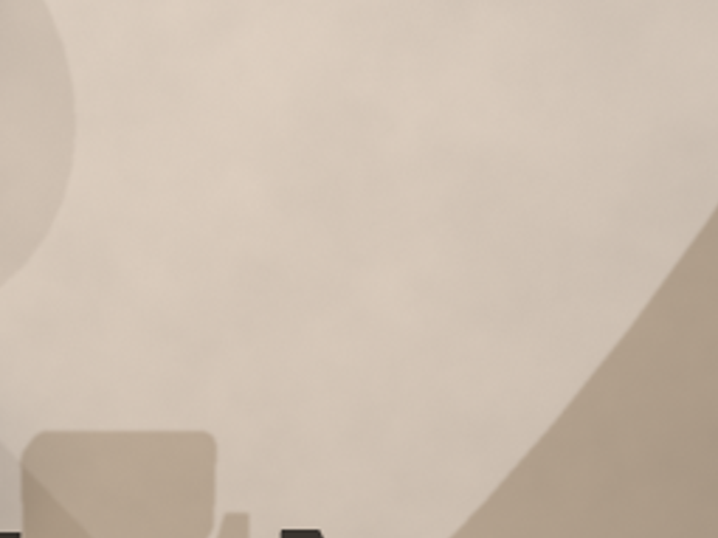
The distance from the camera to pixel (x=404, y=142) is 22.8 cm.
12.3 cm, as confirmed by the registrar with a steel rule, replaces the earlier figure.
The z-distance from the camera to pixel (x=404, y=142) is 12.3 cm.
